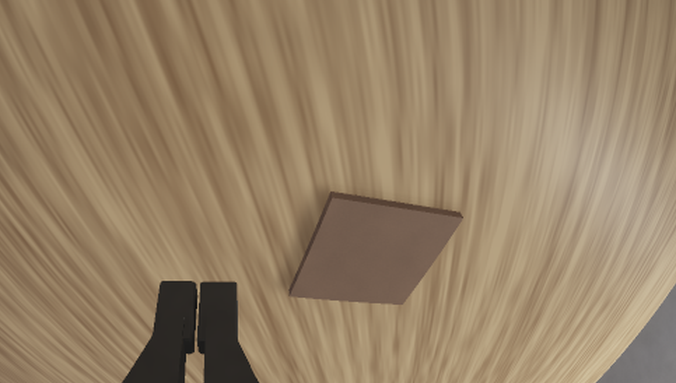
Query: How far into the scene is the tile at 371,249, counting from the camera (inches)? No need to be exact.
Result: Estimated at 6 in.
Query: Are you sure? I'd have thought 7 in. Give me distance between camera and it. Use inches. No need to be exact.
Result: It's 6 in away.
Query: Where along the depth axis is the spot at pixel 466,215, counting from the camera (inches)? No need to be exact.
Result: About 6 in.
